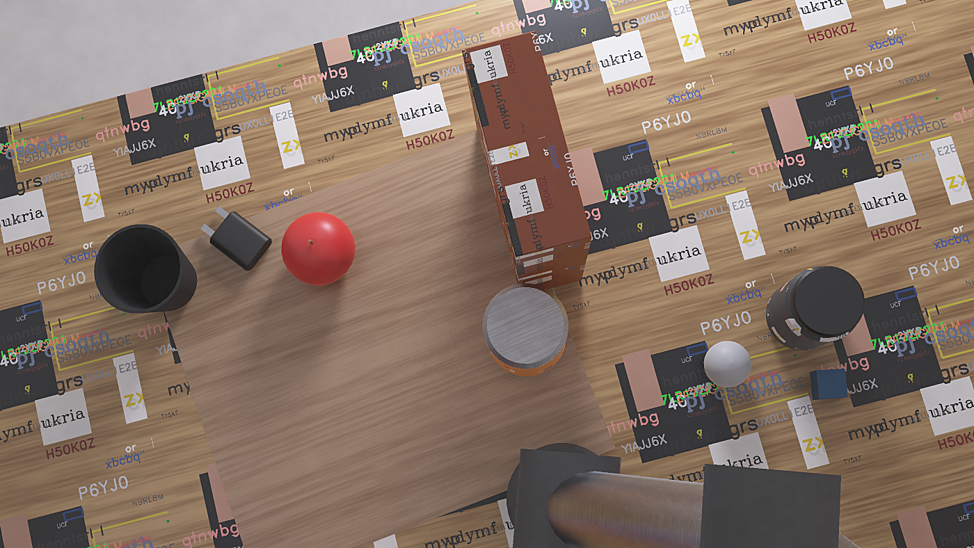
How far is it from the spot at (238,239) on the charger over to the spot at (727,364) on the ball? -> ~473 mm
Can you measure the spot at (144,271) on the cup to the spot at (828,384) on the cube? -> roughly 655 mm
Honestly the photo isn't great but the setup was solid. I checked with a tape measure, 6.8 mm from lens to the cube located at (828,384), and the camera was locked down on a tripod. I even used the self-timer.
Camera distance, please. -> 6.8 mm can't be right. It looks like about 1064 mm.
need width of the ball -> It's about 42 mm across.
